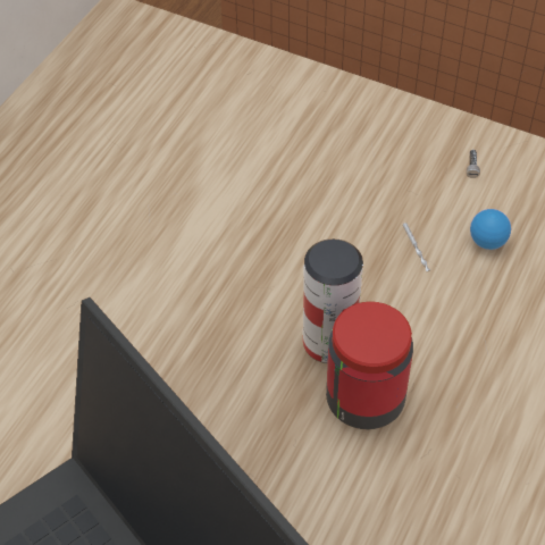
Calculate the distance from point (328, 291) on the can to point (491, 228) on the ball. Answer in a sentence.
They're about 23.9 centimetres apart.

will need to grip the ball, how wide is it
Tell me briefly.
Somewhere near 4.1 centimetres.

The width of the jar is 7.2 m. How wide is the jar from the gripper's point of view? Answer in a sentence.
I think there's been a mix-up: it looks like 7.2 centimetres, not 7.2 m.

